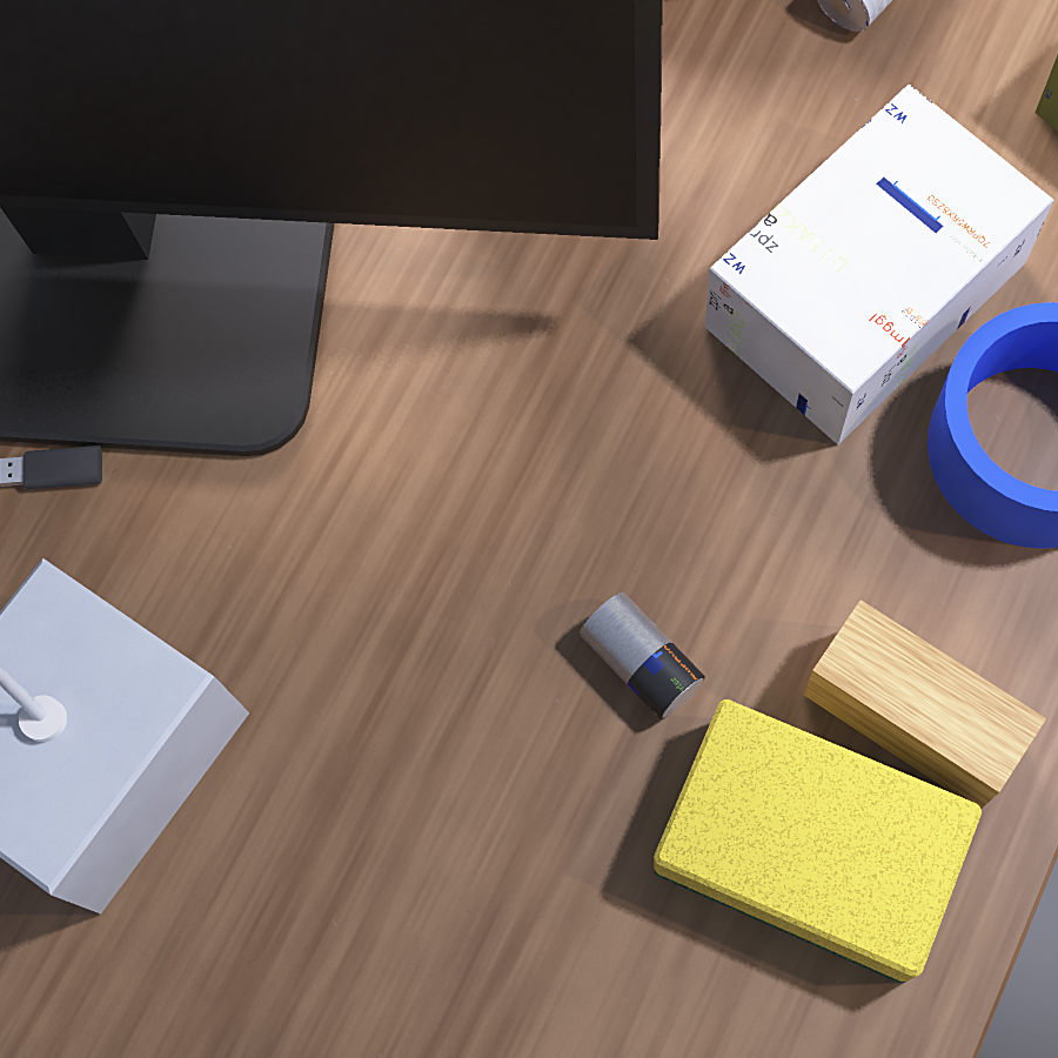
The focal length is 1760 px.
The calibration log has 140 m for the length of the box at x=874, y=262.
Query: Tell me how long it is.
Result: It looks closer to 136 millimeters, so I'd double-check that 140 m.
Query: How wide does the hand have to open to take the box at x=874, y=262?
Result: That'd be about 93 millimeters.
